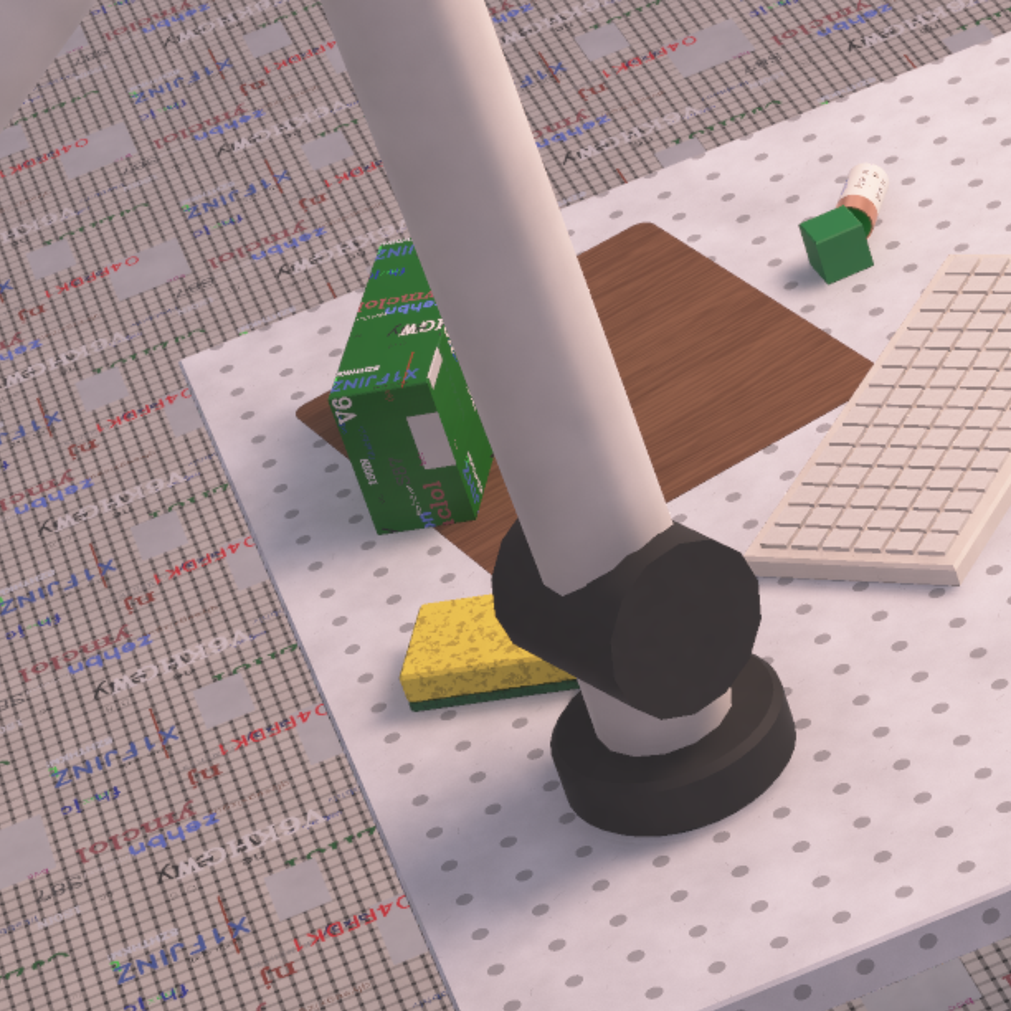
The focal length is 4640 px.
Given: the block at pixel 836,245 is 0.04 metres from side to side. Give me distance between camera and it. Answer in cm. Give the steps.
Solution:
Real size = 4.0 cm (your figure)
Opposite edges: (809, 256), (863, 233)
Apparent size = √((863 - 809)² + (256 - 233)²) = 59 px
Depth = focal length × real size / apparent size = 4640 × 4.0 / 59 = 314.6 cm
